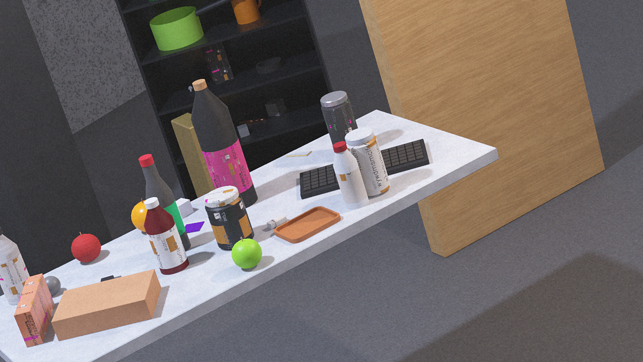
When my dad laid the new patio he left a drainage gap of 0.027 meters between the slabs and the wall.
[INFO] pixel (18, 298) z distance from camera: 3.39 meters
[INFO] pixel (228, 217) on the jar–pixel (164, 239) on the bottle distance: 0.14 meters
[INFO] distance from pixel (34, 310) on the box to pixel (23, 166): 1.71 meters
